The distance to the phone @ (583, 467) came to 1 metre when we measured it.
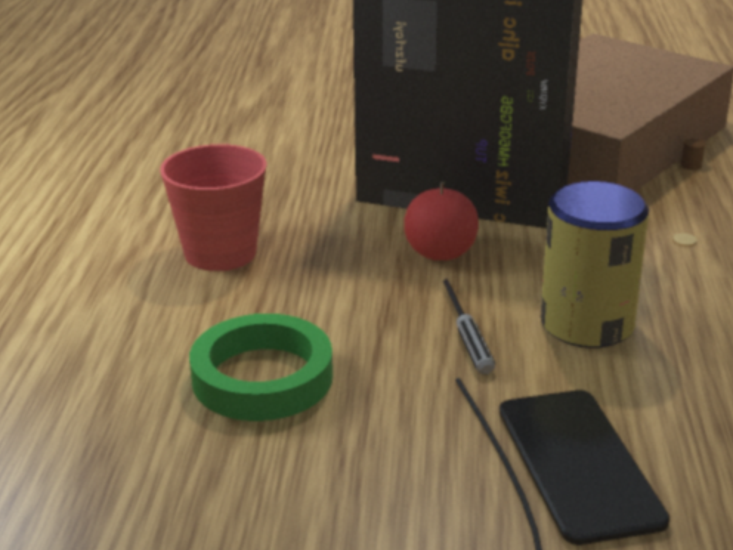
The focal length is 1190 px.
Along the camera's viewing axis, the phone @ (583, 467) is 1 metre out.
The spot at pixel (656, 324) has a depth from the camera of 1.208 metres.
